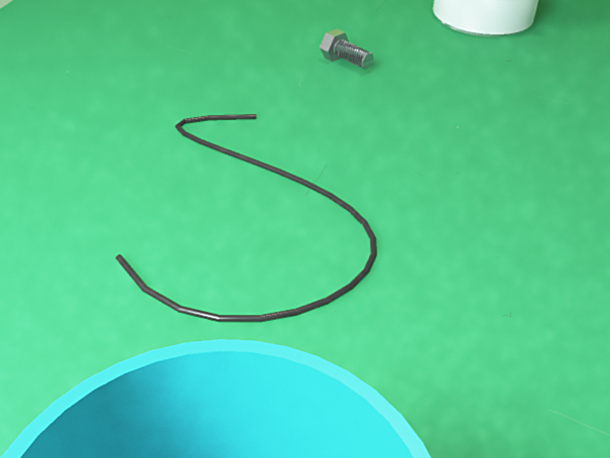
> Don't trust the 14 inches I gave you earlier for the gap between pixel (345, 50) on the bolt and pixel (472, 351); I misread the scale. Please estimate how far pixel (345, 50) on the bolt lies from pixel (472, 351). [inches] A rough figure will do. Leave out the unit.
10
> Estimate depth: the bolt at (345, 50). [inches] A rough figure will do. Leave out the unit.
19
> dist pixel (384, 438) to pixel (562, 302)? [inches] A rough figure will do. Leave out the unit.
8
